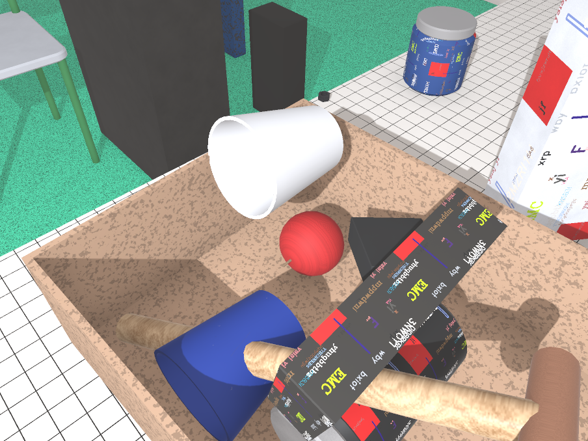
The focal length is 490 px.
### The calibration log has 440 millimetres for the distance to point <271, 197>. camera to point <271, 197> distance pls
The camera is 440 millimetres from point <271, 197>.

